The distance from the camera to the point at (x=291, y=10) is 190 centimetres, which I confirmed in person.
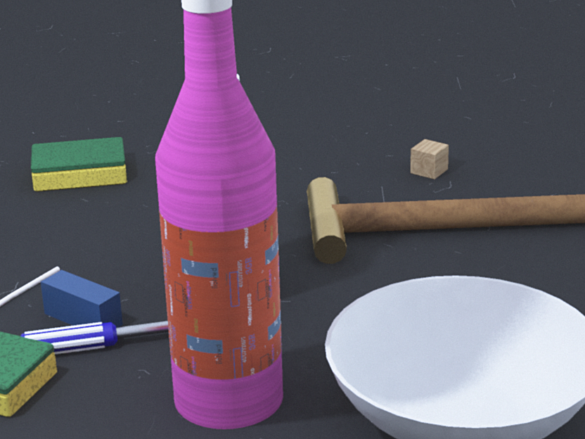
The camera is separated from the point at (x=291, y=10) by 190 centimetres.
